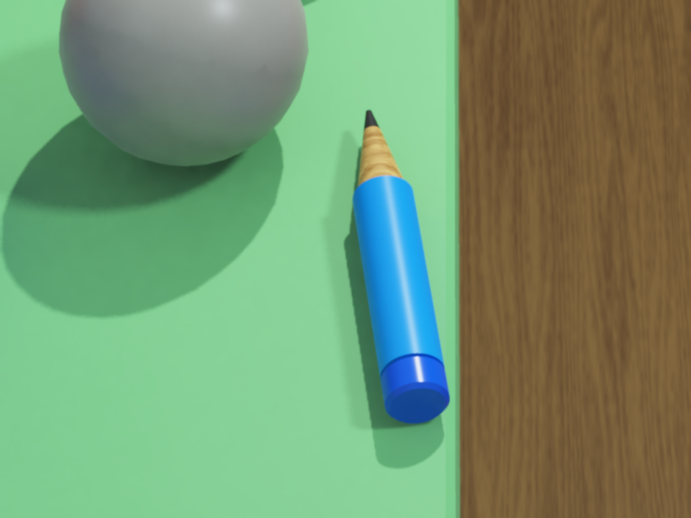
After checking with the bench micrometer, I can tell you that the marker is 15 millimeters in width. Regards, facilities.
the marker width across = 15 millimeters
